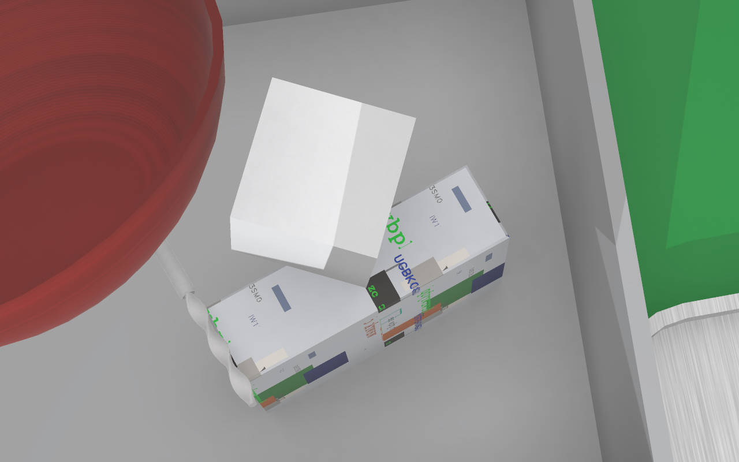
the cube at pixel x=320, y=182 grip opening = 4.2 cm
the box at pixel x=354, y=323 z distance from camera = 48.7 cm
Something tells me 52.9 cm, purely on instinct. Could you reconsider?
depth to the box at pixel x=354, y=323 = 48.7 cm
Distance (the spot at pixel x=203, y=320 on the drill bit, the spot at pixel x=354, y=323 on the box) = 4.6 cm
